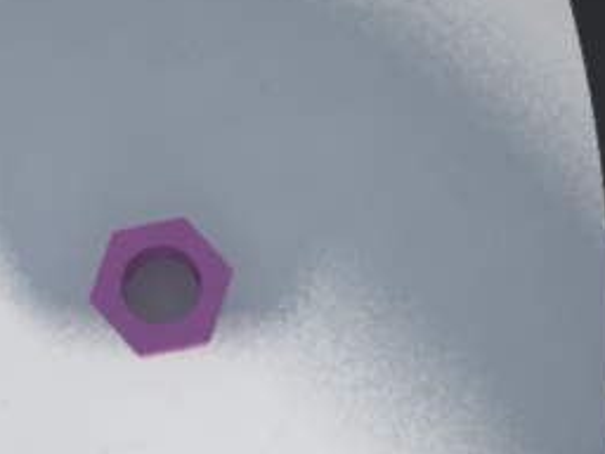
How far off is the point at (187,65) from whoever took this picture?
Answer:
22.9 cm.
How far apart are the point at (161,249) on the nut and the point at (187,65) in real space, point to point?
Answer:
7.5 cm.
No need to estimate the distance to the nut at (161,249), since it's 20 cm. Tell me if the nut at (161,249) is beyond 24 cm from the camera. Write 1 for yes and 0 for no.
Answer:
0
